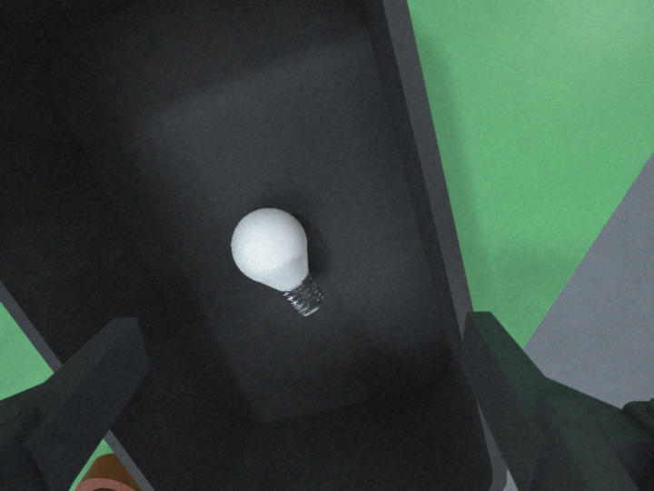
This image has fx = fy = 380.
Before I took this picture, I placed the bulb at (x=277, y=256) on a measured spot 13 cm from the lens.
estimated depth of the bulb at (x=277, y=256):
13 cm
